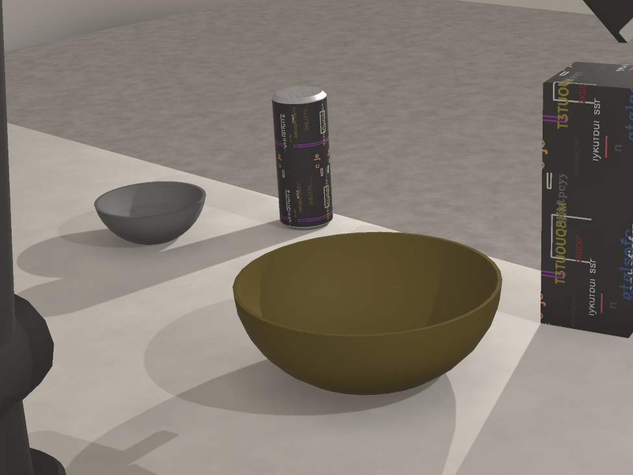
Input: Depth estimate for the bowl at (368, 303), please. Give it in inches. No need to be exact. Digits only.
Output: 39
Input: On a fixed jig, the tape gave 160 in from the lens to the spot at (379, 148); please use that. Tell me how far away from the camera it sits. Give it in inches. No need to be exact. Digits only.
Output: 160
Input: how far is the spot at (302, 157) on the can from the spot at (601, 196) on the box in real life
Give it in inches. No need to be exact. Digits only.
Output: 14
